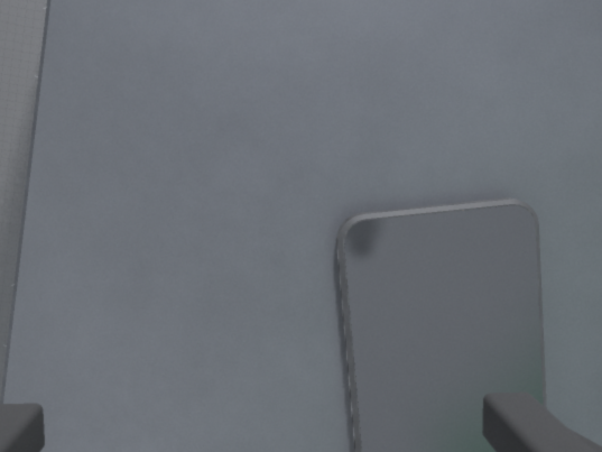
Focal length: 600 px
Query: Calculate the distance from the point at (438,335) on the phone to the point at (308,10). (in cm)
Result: Approximately 12cm
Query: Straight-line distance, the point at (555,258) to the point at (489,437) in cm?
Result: Approximately 12cm
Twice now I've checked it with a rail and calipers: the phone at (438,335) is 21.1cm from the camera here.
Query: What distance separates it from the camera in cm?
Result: 21.1cm
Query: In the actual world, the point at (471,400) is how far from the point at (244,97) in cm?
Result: Approximately 13.3cm
